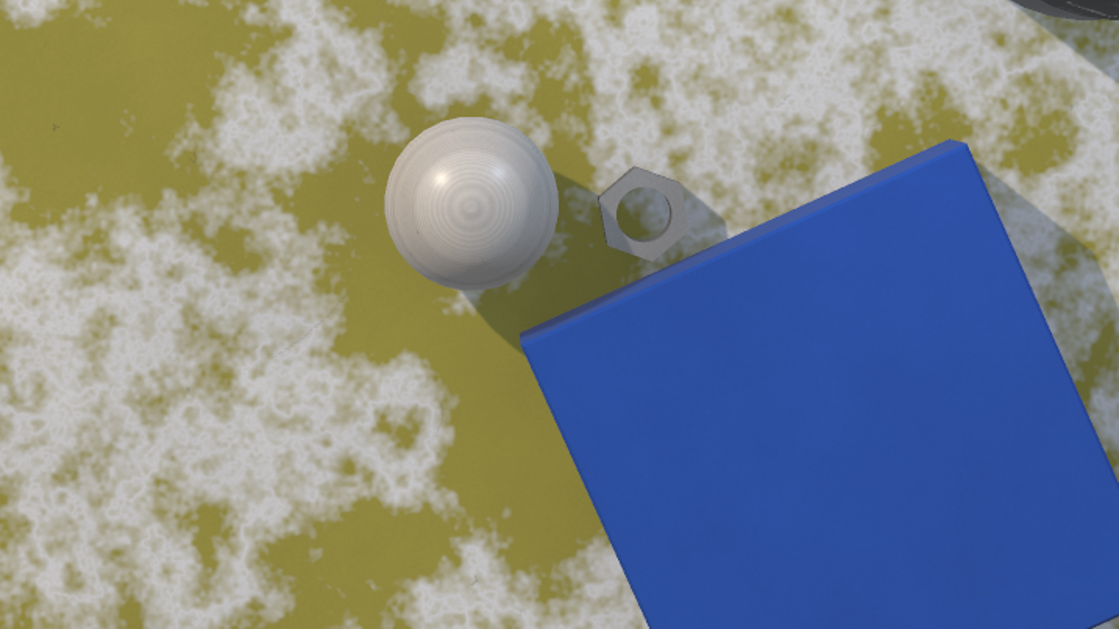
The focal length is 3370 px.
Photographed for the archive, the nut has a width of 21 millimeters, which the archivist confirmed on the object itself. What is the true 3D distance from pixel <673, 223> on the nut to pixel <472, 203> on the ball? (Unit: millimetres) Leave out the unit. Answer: 54
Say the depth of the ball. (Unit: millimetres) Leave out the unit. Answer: 727
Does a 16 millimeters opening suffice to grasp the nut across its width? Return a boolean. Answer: false
